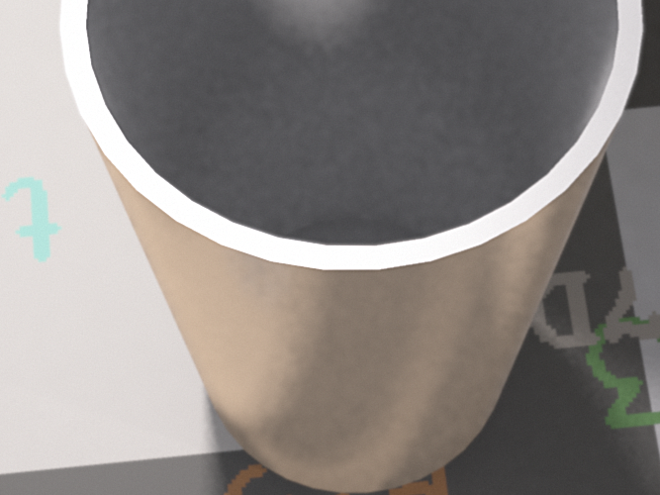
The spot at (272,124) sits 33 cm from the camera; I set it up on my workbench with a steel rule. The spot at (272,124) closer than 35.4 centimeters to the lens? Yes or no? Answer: yes
